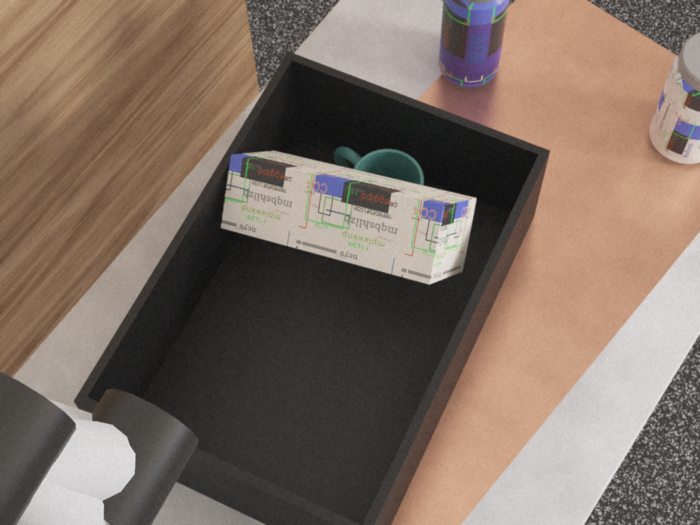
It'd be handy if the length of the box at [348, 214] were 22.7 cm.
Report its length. 21.8 cm or so.
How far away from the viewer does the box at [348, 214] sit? The camera is 98.6 cm from the box at [348, 214].
